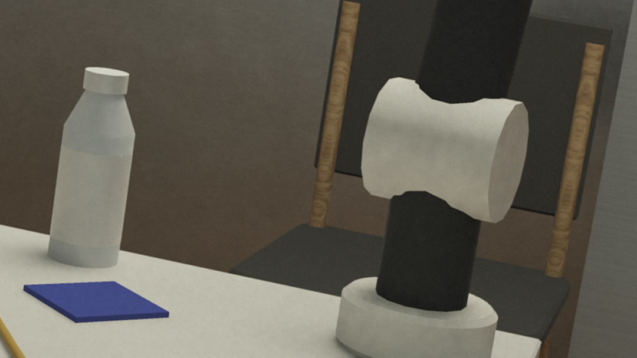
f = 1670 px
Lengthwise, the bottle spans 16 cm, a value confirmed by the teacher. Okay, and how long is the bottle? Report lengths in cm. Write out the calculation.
Real size = 16.0 cm (given)
There's nothing to calculate: the length is 16.0 cm.
